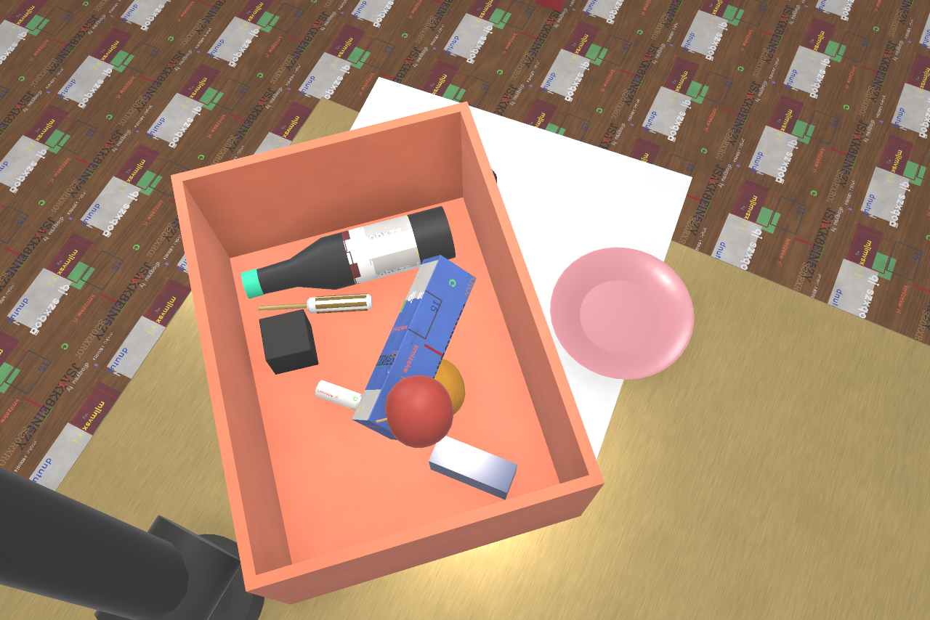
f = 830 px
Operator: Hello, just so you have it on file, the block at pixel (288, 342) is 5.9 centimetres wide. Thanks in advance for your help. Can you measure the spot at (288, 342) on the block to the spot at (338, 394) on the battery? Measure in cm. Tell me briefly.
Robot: It comes to 8.6 centimetres.
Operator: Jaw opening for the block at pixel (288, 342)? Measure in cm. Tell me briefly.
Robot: I'll go with the given 5.9 centimetres.
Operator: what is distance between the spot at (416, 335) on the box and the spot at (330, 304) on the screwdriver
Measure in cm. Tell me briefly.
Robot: 17.8 centimetres
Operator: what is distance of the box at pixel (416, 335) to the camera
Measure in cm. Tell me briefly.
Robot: 91.1 centimetres from the camera.
